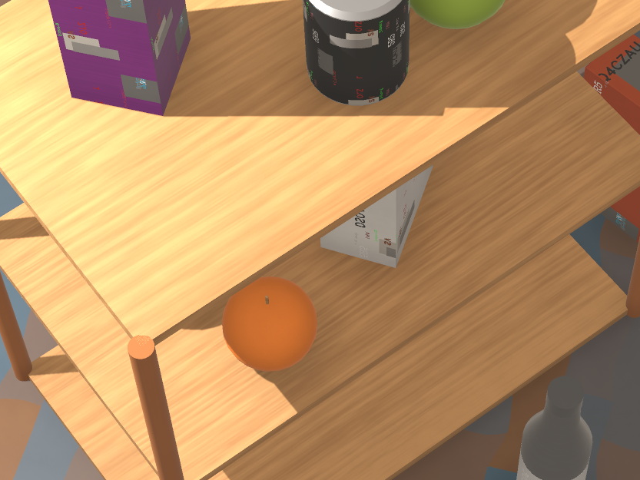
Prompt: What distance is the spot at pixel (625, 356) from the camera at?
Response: about 1.92 metres

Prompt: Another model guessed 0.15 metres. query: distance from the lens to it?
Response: about 1.92 metres

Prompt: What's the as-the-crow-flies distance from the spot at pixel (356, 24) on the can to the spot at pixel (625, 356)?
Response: about 0.67 metres

